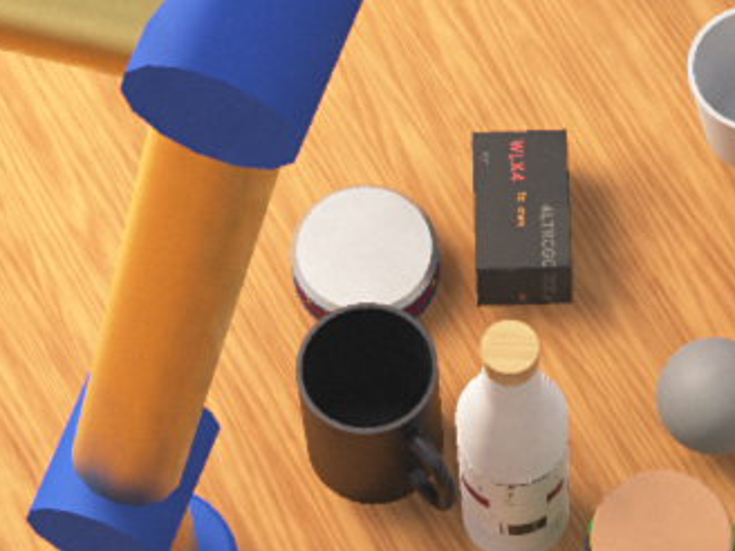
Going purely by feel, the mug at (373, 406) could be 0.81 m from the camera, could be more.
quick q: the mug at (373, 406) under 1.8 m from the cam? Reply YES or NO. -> NO.
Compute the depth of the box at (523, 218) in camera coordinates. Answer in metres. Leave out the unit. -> 2.38
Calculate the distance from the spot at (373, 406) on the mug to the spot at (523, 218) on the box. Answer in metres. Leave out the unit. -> 0.14
